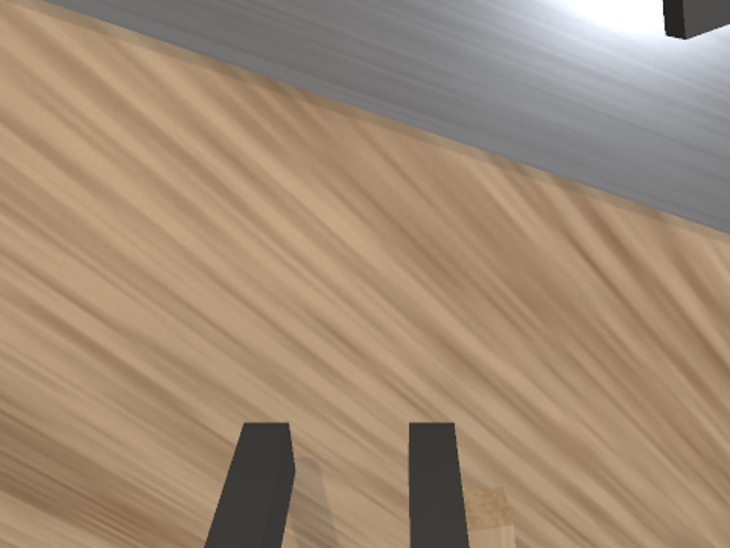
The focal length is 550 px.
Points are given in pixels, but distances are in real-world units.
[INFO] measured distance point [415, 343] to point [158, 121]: 0.068 m
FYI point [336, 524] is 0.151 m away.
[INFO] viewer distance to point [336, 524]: 0.151 m
